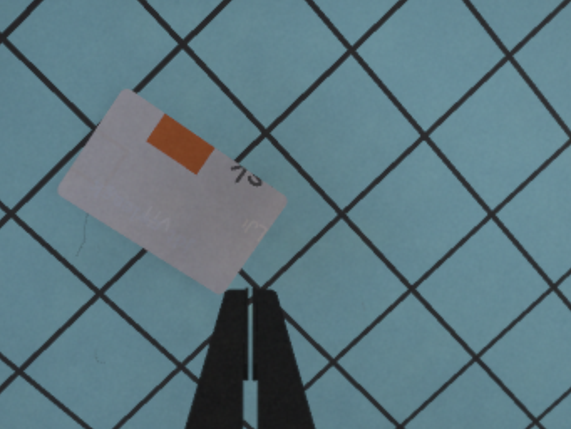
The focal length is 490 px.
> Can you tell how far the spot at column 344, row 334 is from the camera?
Depth: 9.5 inches.
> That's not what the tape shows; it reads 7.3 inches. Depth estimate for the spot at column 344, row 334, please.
It's 7.3 inches away.
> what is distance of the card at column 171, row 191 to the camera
Depth: 6.3 inches.
